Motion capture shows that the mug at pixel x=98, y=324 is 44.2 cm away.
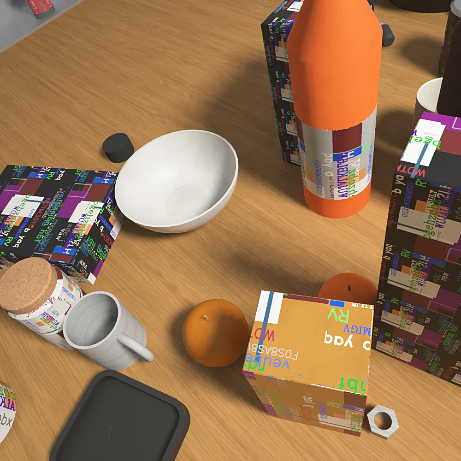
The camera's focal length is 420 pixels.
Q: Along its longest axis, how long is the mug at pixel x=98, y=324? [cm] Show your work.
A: Distance from the camera = 44.2 cm (given)
Endpoints: (74, 302), (134, 362)
Size in the image = √((134 − 74)² + (362 − 302)²) = 85 px
Actual size = distance from the camera × size in the image ÷ focal length = 44.2 × 85 ÷ 420 = 8.9 cm
